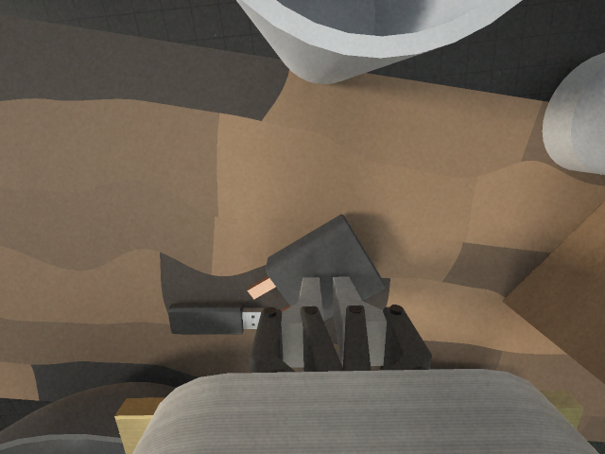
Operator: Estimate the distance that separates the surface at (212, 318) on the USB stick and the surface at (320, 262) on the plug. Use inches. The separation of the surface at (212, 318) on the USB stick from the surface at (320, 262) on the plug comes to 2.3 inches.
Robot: I get 2.3 inches.
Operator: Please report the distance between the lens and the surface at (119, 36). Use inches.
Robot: That's 3.8 inches.
